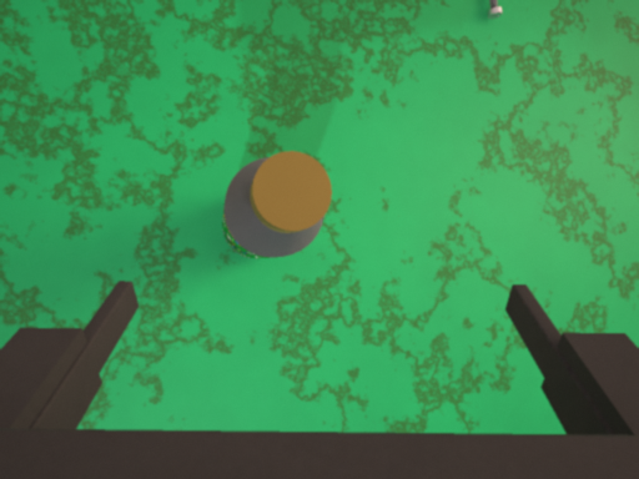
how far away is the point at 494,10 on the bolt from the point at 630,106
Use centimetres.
Just about 17 centimeters.

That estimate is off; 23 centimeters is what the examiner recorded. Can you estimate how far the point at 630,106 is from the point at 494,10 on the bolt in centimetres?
I get 23 centimeters.

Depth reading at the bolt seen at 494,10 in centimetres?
The depth is 48 centimeters.

